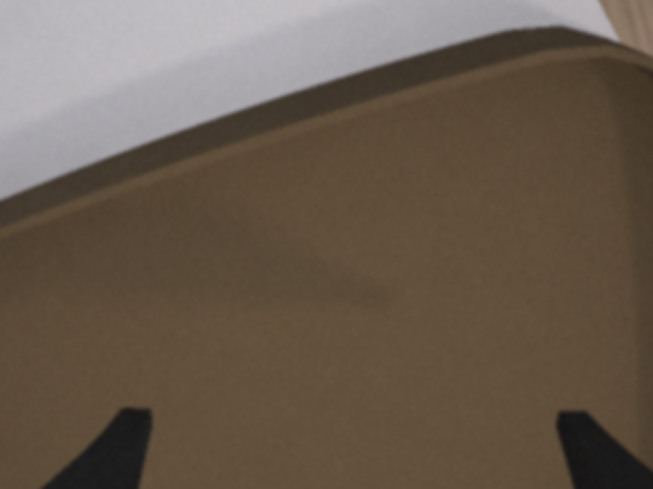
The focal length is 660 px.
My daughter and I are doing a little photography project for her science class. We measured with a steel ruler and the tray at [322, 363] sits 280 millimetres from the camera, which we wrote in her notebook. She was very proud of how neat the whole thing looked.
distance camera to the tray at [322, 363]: 280 millimetres
